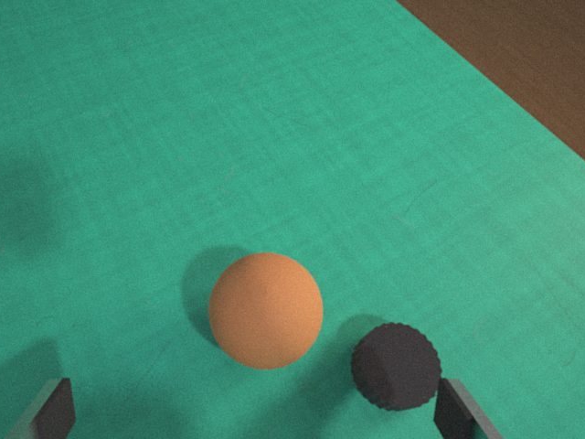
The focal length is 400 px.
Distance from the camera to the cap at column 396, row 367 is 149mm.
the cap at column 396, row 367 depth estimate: 149mm.
